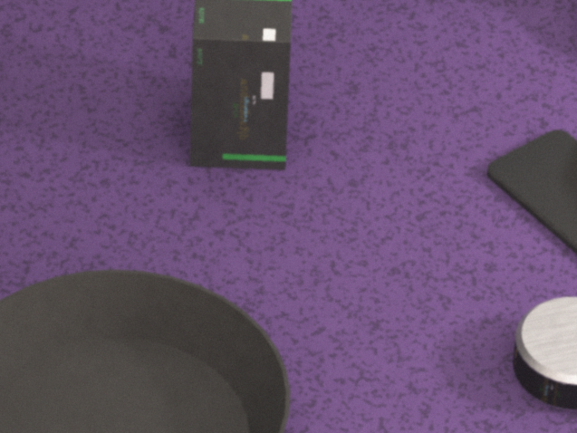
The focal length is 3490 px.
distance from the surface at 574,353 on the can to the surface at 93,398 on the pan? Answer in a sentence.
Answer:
Going straight from the surface at 574,353 on the can to the surface at 93,398 on the pan covers 34 centimetres.
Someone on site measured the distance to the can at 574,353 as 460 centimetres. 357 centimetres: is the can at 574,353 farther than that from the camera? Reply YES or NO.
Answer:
YES.
